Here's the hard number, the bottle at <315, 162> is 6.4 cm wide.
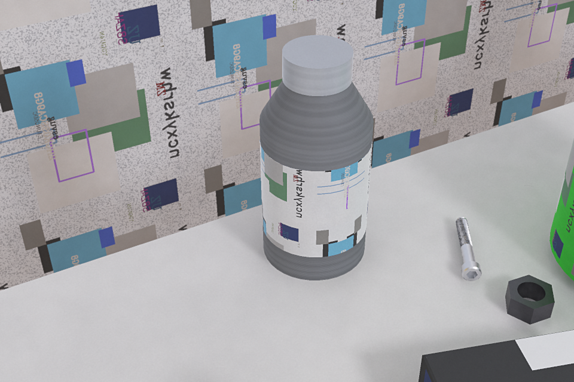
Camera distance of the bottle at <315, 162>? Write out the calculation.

Physical size ≈ 6.4 cm (your figure)
Opposite edges: (260, 157), (371, 157)
Size in the image = 371 − 260 = 111 px
Focal length ≈ 810 px
Distance = focal length × physical size / size in the image = 810 × 6.4 / 111 = 46.7 cm
